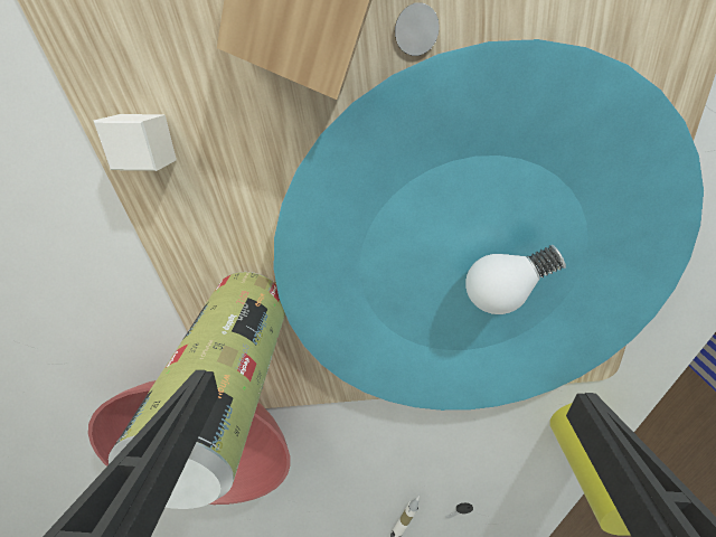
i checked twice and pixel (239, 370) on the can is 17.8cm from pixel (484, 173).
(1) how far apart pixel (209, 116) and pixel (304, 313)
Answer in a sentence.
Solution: A straight line from pixel (209, 116) to pixel (304, 313) would be 13.8cm long.
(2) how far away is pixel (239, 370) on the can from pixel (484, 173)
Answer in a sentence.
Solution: Measured point to point, pixel (239, 370) on the can and pixel (484, 173) are 17.8cm apart.
